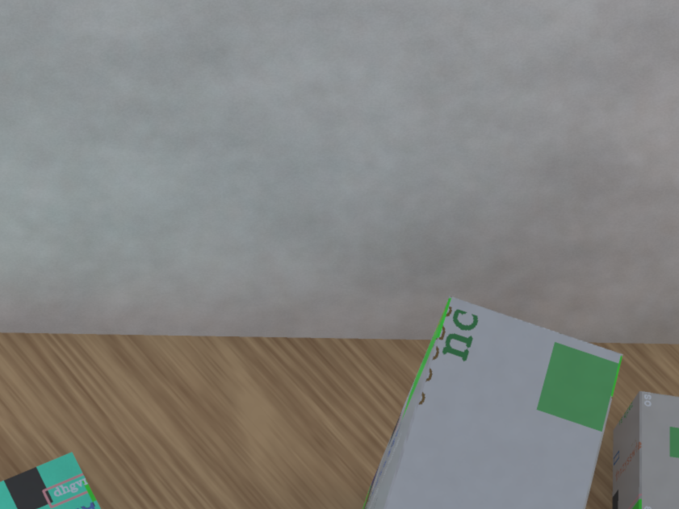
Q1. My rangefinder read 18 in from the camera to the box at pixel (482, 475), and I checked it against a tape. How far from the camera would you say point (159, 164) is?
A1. 20.6 in

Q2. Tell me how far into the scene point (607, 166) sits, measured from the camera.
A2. 21.2 in

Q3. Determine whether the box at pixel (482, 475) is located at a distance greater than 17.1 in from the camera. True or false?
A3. true

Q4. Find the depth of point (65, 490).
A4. 22.3 in

